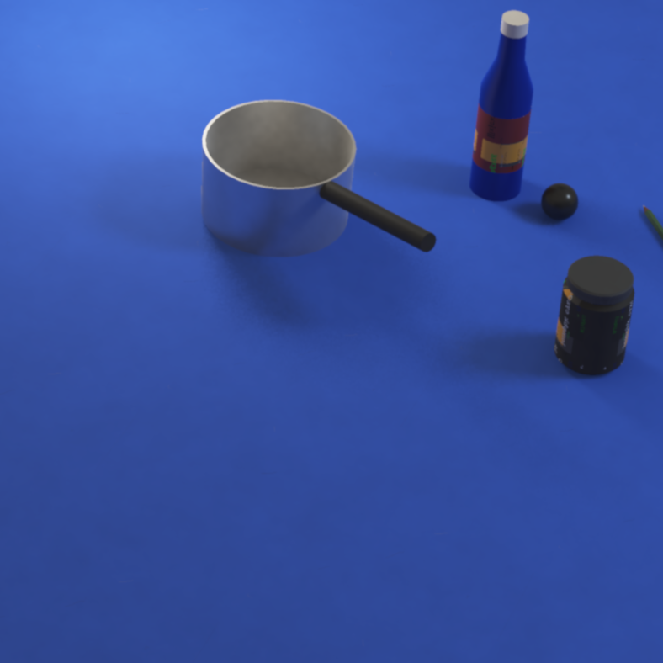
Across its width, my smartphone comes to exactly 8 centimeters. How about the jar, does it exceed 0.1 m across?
Nope
